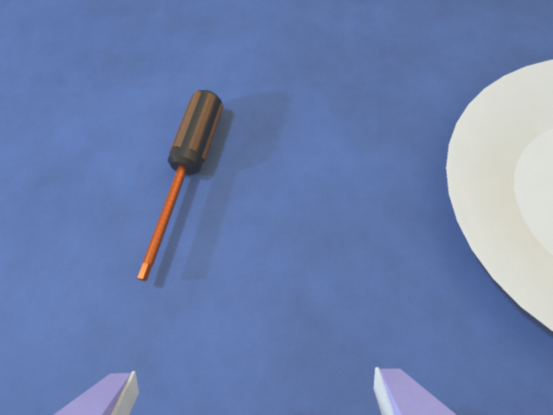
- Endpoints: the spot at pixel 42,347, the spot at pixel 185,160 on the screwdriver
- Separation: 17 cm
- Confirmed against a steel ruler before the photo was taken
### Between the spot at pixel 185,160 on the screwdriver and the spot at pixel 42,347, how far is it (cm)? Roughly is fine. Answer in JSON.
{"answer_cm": 17}

